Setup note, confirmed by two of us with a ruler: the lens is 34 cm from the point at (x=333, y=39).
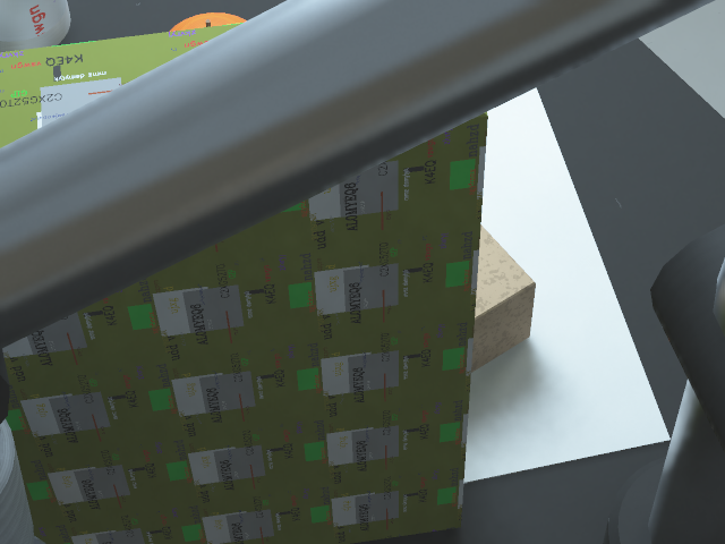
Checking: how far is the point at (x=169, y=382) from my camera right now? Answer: Depth: 53 cm.
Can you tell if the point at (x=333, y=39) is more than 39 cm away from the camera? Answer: no
